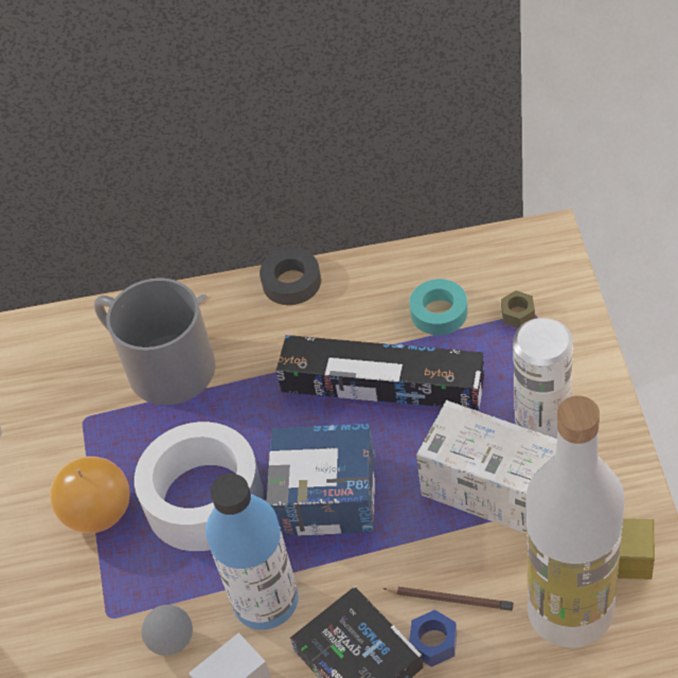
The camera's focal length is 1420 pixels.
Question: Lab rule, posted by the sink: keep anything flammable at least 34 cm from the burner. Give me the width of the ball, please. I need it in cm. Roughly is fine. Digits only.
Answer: 4

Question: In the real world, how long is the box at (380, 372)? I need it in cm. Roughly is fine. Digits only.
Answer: 20

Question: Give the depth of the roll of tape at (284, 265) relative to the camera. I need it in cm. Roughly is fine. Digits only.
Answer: 147

